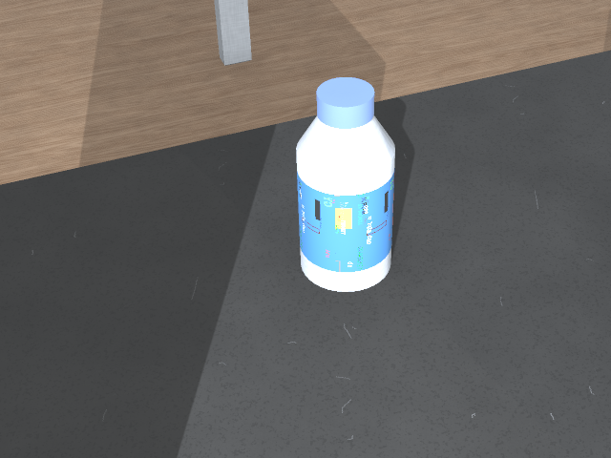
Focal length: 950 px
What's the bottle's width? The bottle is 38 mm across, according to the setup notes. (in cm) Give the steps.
Real size ≈ 3.8 cm, as given
Answer: 3.8 cm
